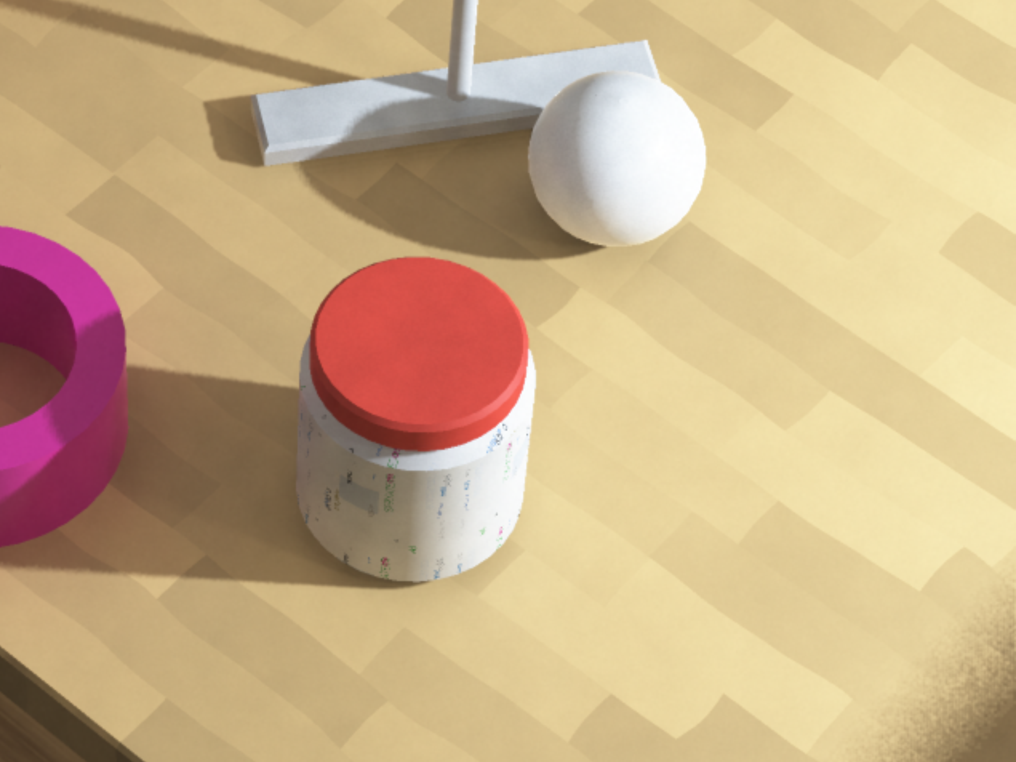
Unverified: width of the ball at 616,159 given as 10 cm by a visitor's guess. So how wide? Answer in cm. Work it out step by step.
Depth ≈ 144.1 cm
Edges: (528, 158), (704, 158)
Apparent size = 704 - 528 = 176 px
Focal length ≈ 3840 px
Real size = depth × apparent size / focal length = 144.1 × 176 / 3840 = 6.6 cm
